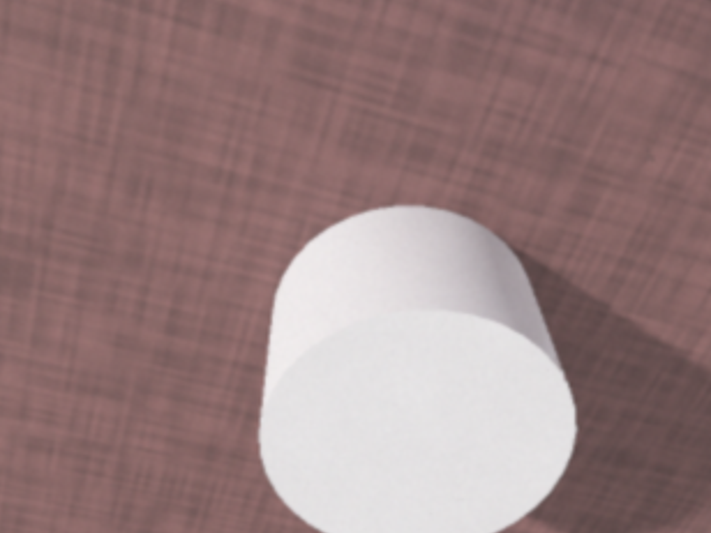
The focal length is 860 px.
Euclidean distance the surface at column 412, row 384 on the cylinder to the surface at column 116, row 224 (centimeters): 6.8
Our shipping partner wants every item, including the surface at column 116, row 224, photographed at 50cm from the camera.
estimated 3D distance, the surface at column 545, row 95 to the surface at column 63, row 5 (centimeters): 8.6
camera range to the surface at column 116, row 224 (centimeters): 17
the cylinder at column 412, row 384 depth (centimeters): 14.4
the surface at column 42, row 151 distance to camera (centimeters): 16.2
